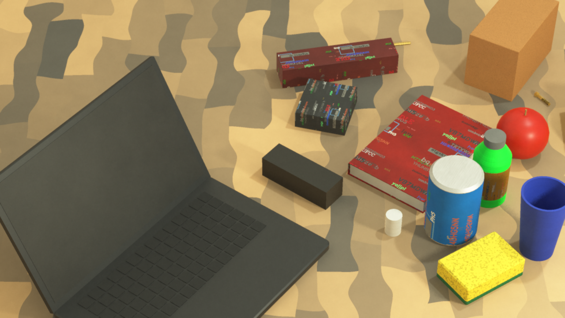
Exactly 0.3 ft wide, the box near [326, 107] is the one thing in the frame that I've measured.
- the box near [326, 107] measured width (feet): 0.3
